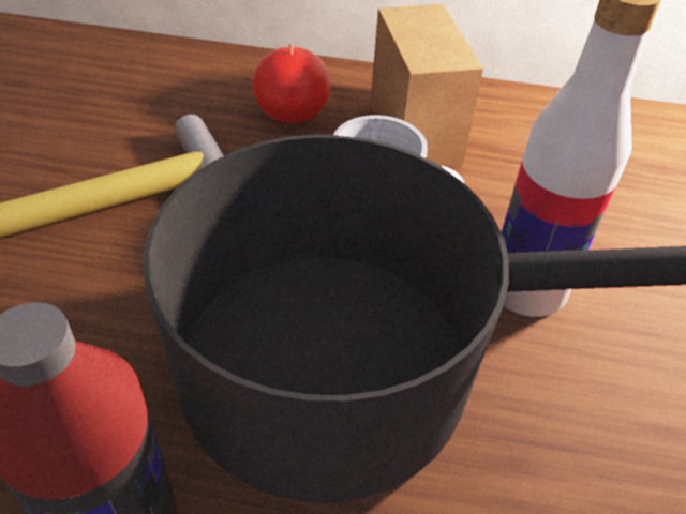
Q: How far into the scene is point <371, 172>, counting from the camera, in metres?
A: Estimated at 0.468 m.
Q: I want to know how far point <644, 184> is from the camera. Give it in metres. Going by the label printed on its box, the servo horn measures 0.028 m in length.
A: Depth: 0.613 m.
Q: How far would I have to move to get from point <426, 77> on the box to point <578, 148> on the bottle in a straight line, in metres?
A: I get 0.176 m.
